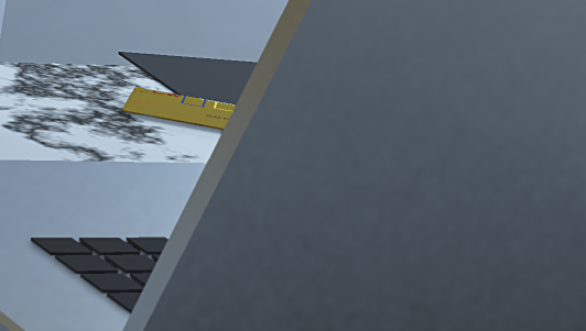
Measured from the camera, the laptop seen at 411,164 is 64.5 centimeters away.
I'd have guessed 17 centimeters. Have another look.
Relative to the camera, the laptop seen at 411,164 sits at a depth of 64.5 centimeters.
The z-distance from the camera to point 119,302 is 75.2 centimeters.
